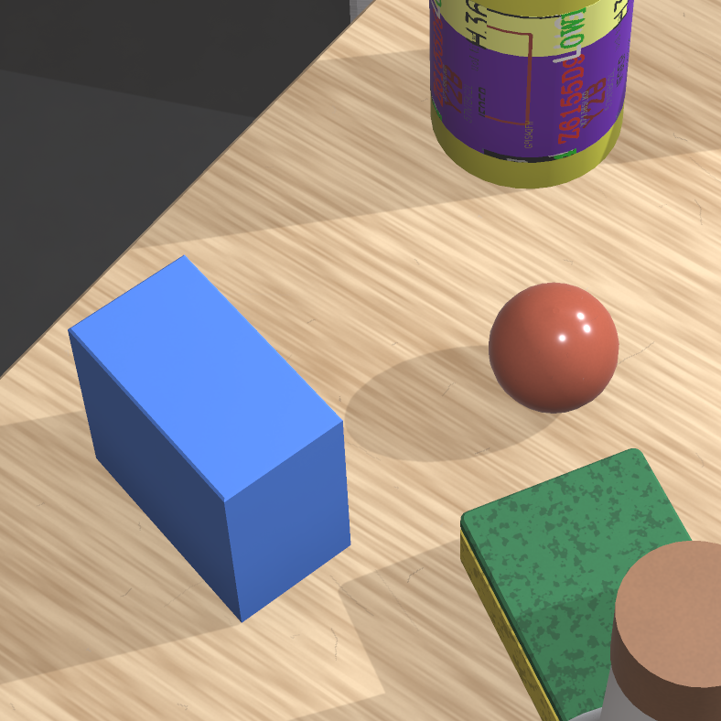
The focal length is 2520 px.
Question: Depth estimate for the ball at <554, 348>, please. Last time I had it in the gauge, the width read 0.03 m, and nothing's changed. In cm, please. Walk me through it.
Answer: True span = 3.0 cm (from the question)
Edge pixels: (489, 348), (618, 348)
Span in pixels = 618 - 489 = 129 px
Distance from the camera = focal length * true span / span in pixels = 2520 * 3.0 / 129 = 58.6 cm
